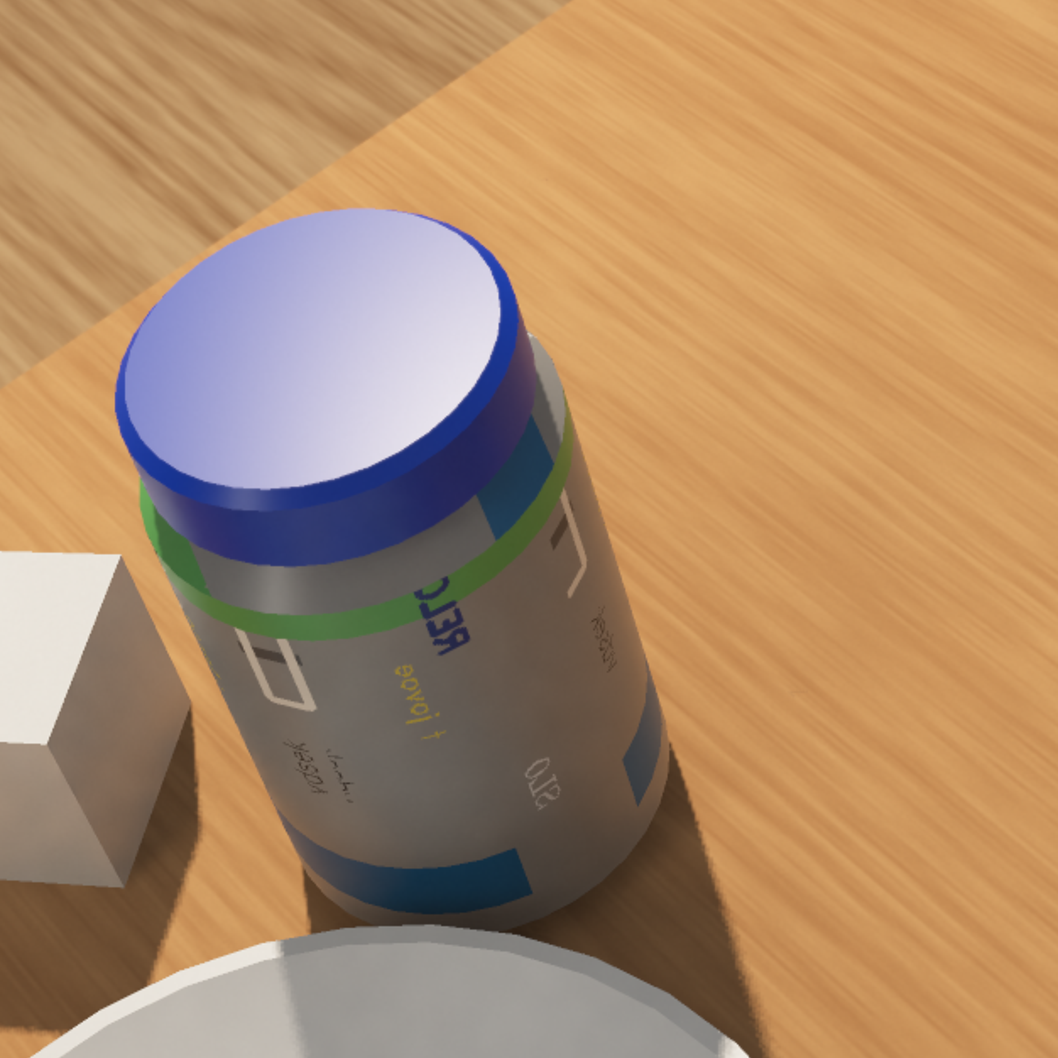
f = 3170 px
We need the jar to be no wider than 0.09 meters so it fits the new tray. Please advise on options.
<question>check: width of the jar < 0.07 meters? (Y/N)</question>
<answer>Y</answer>
